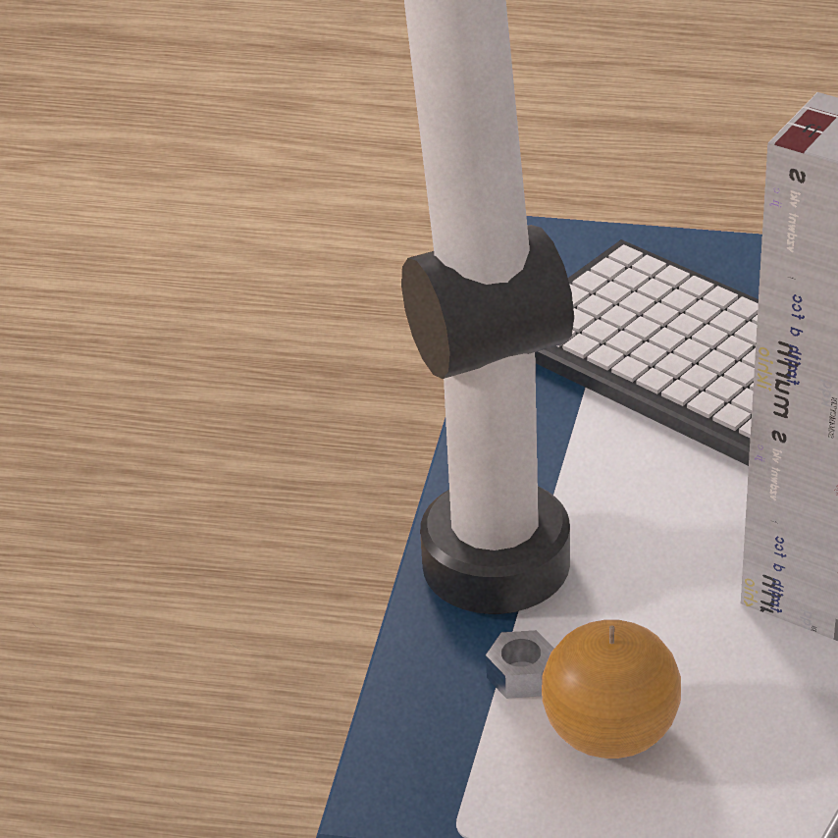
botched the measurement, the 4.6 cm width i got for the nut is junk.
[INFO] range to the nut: 115.3 cm
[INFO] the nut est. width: 3.1 cm
